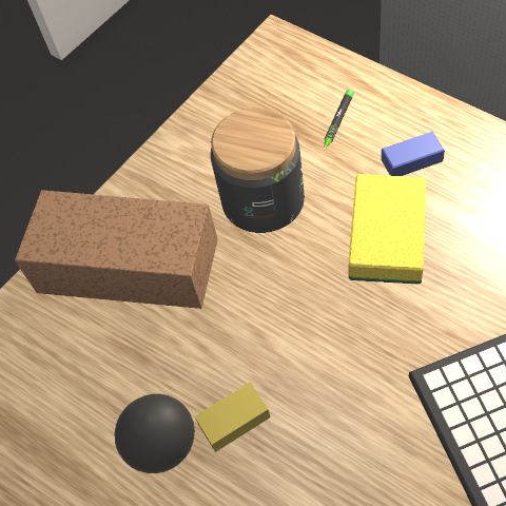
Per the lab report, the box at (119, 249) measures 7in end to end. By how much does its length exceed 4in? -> 3in.
